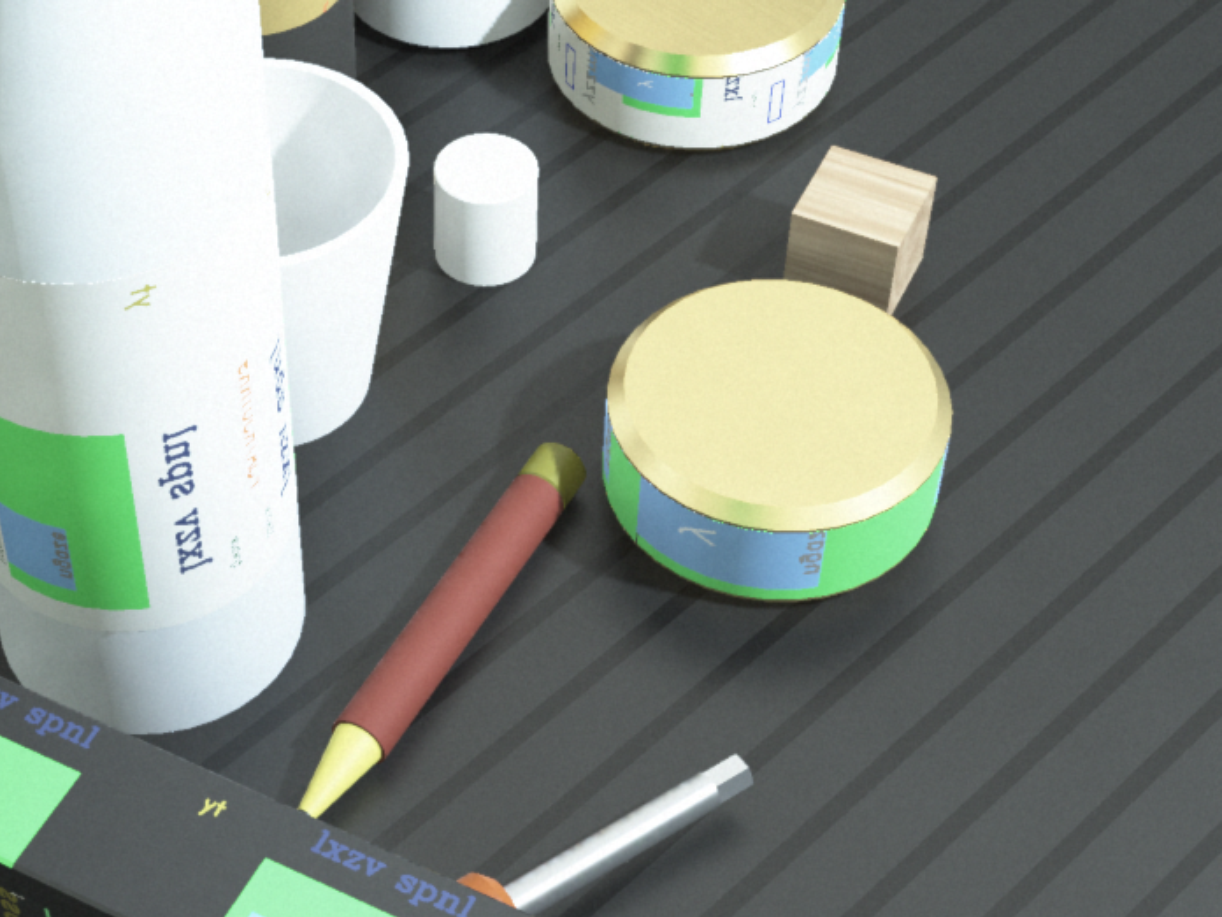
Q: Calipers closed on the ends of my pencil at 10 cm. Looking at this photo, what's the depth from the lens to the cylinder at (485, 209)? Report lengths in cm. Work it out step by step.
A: Real size ≈ 4.1 cm
Opposite edges: (485, 134), (485, 285)
Apparent size = 285 - 134 = 151 px
Focal length ≈ 2600 px
Depth = focal length * real size / apparent size = 2600 * 4.1 / 151 = 70.6 cm
